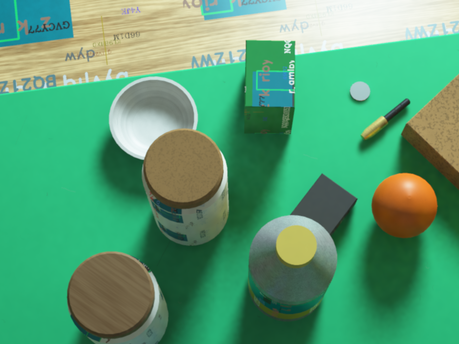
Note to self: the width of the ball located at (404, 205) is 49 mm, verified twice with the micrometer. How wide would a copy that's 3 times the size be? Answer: 147 mm
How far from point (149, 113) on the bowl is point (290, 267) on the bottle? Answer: Approx. 223 mm
